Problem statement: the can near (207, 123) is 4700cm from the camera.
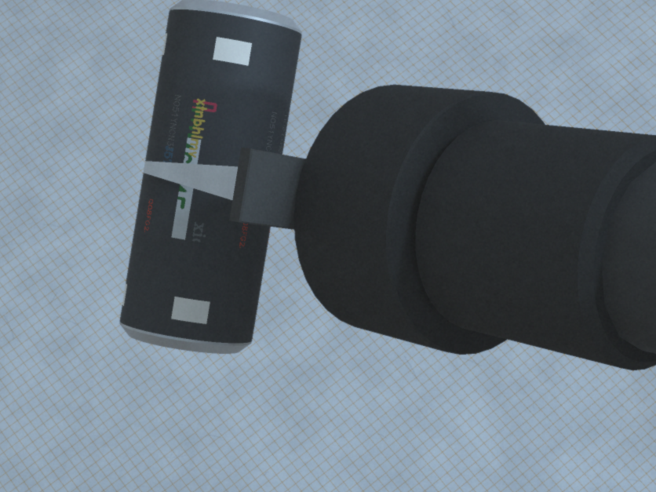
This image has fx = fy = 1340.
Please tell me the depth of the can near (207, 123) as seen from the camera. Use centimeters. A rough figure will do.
That 4700cm doesn't fit this picture. I'd estimate 51cm.
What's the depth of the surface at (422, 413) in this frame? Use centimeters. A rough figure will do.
about 145cm
